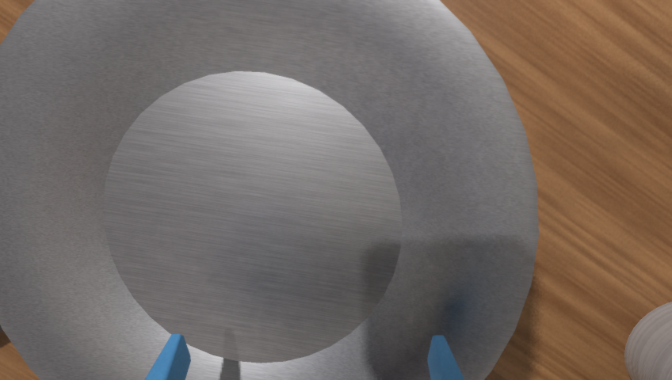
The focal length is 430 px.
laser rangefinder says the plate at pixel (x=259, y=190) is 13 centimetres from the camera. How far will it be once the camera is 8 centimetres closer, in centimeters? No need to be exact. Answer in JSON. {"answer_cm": 5}
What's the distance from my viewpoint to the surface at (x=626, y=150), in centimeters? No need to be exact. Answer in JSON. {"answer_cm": 12}
